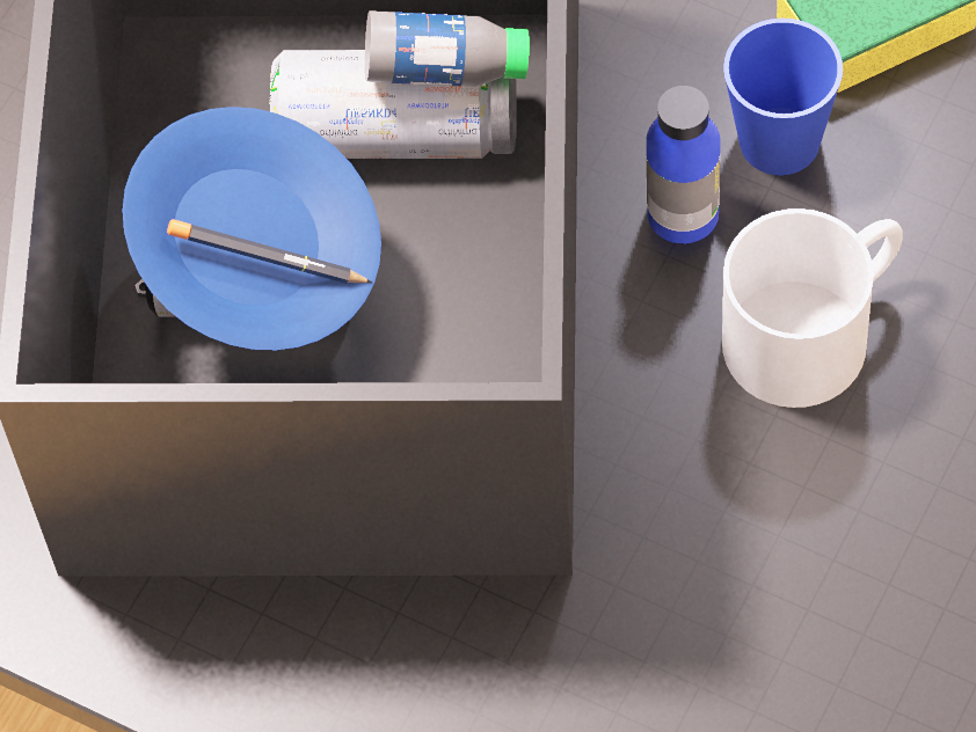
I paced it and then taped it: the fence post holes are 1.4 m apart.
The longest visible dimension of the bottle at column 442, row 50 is 0.1 m.
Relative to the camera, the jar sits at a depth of 2.1 m.
